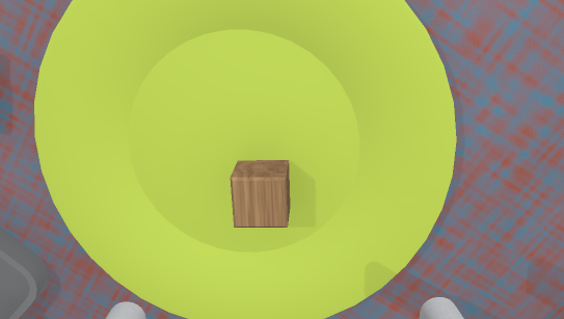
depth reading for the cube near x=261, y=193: 10.3 inches.
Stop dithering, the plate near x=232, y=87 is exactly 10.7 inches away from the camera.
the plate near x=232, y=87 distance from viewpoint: 10.7 inches.
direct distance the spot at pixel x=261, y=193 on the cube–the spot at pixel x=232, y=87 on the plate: 2.3 inches.
